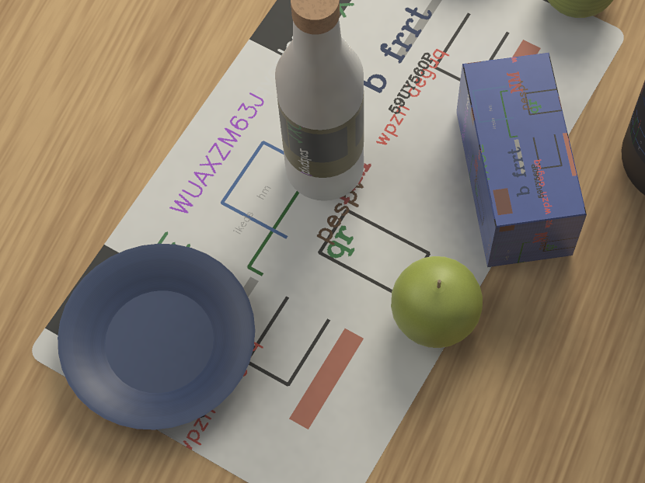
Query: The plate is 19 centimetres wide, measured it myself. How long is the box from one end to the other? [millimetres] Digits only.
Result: 204
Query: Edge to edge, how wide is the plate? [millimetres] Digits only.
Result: 190
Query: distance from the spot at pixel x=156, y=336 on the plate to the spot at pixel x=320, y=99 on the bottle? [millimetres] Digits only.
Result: 301
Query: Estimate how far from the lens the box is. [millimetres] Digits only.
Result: 1369
